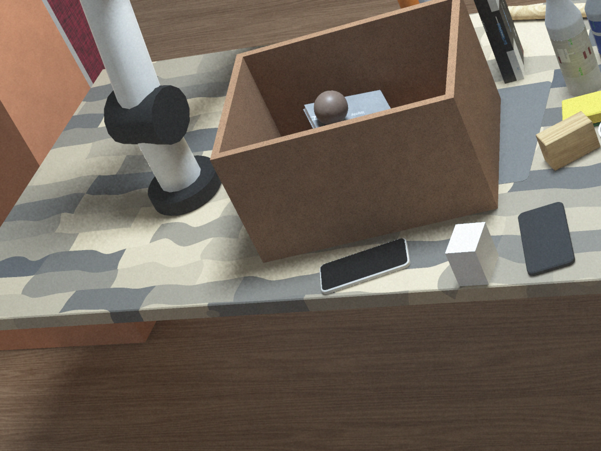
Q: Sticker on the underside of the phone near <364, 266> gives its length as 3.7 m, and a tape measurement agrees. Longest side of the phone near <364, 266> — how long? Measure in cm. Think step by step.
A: 3.7 m can't be right, so I'll go by the picture.
Distance from the camera ≈ 254.4 cm
Endpoints: (321, 280), (408, 251)
Size in pixels = √((408 - 321)² + (280 - 251)²) = 92 px
Focal length ≈ 1630 px
True size = distance from the camera · size in pixels / focal length = 254.4 · 92 / 1630 = 14.4 cm
